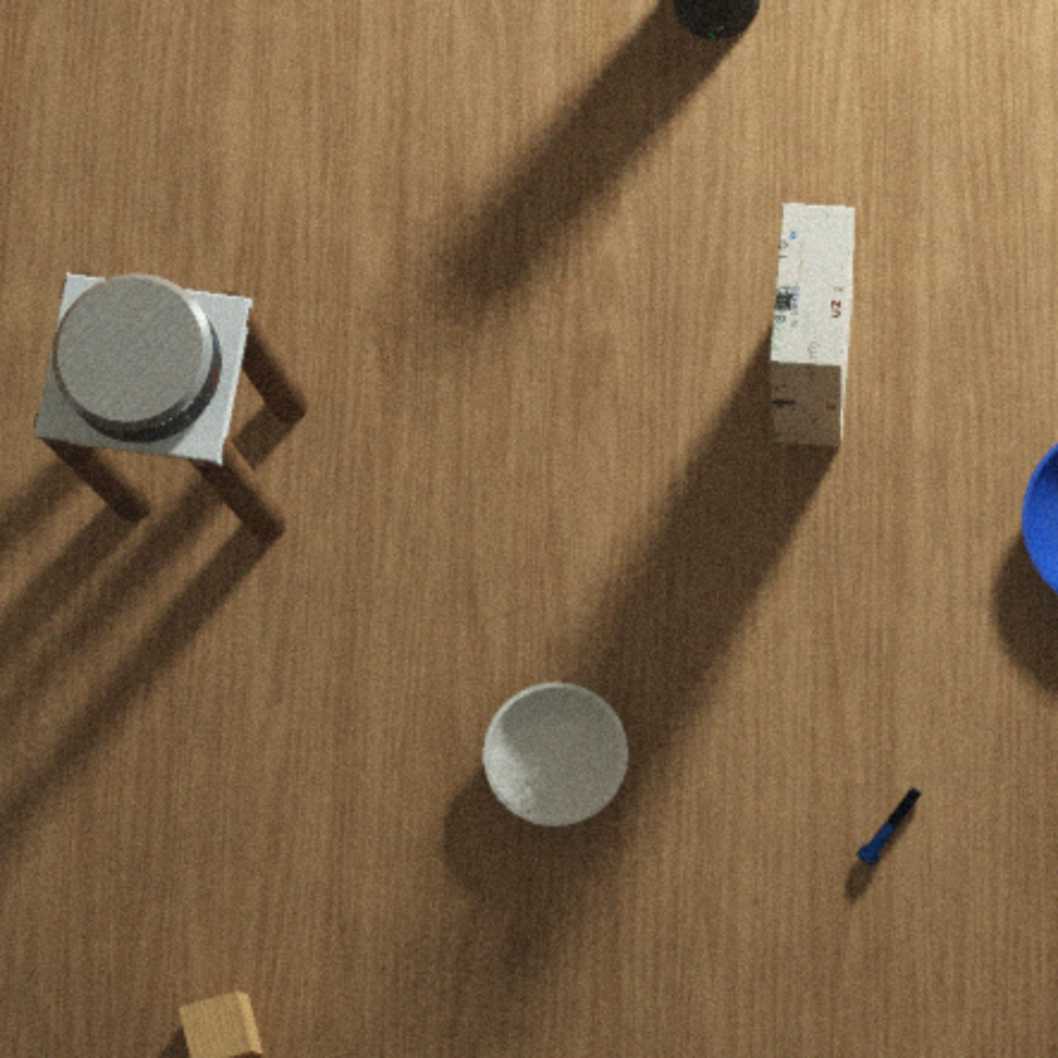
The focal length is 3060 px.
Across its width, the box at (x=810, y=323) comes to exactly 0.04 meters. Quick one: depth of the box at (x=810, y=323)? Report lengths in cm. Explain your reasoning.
Real size = 4.0 cm (as stated)
Opposite edges: (775, 321), (848, 327)
Apparent size = √((848 - 775)² + (327 - 321)²) = 73 px
Distance from the camera = focal length · real size / apparent size = 3060 · 4.0 / 73 = 167.7 cm
